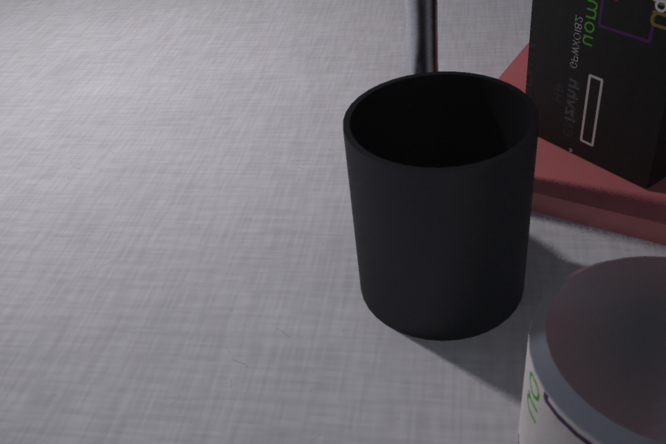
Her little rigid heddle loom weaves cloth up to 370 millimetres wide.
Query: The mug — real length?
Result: Roughly 128 millimetres
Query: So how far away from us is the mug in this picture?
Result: Roughly 286 millimetres
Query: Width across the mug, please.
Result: Roughly 79 millimetres
